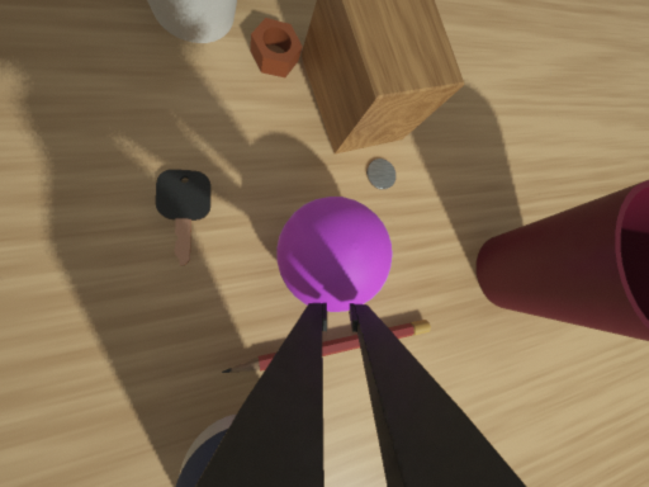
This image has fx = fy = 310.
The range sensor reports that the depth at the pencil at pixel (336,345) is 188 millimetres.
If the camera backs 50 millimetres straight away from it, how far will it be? 238 millimetres.
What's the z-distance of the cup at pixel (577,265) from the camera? 156 millimetres.
